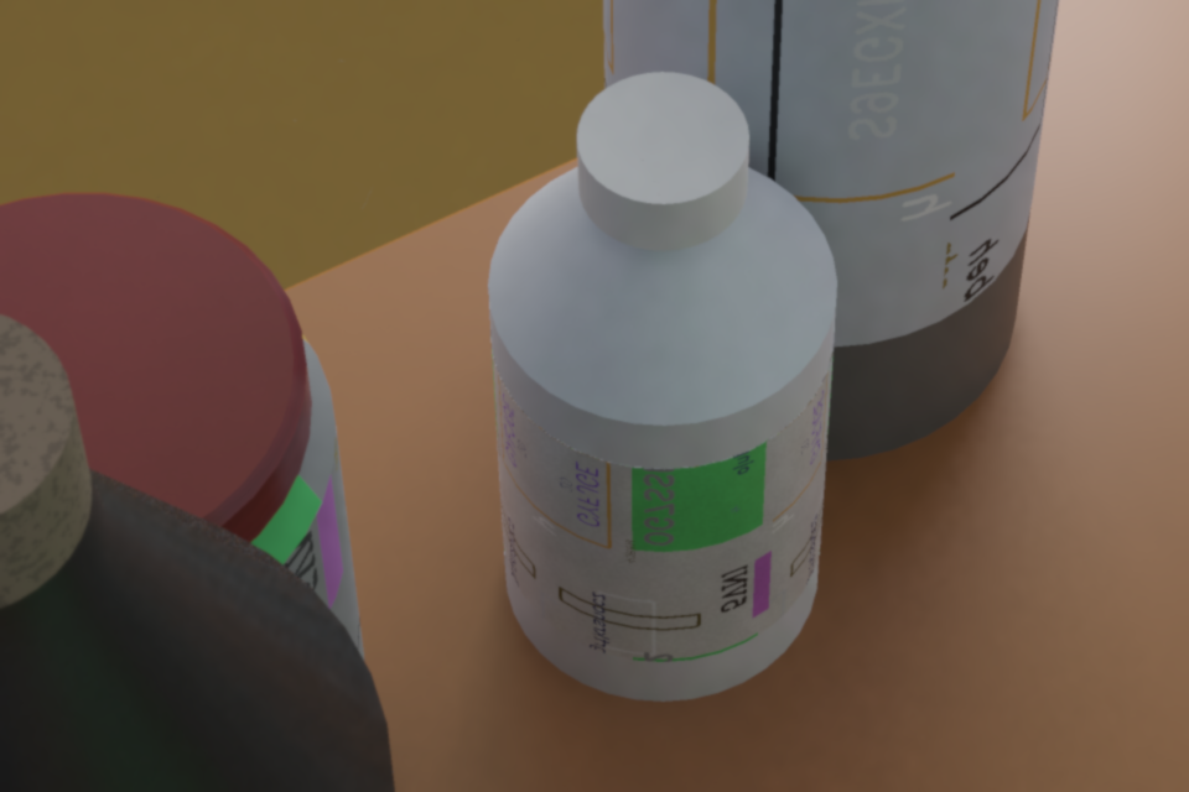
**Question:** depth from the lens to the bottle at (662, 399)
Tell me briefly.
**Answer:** Somewhere near 63.9 cm.

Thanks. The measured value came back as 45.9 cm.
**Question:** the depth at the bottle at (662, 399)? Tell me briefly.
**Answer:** It's 45.9 cm, as stated.

